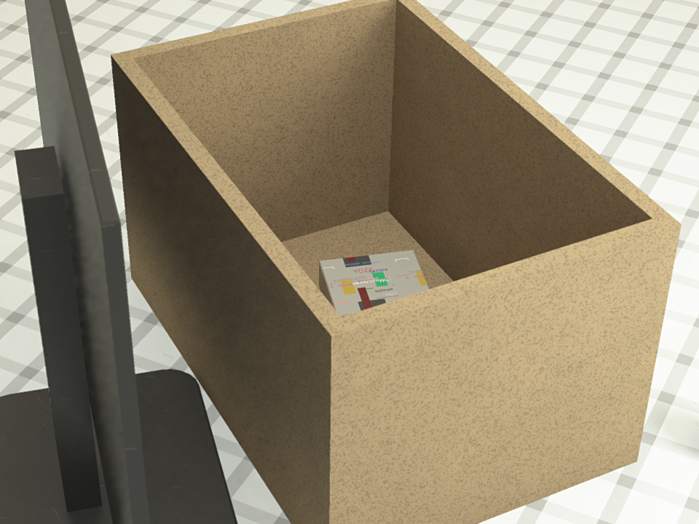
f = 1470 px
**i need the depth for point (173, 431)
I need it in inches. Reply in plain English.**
In camera coordinates, point (173, 431) has a depth of 43.8 inches.

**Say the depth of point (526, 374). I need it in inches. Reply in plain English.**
Point (526, 374) is at a depth of 38.9 inches.

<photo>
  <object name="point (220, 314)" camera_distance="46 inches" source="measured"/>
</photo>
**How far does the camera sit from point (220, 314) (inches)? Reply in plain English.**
Along the camera's viewing axis, point (220, 314) is 46 inches out.

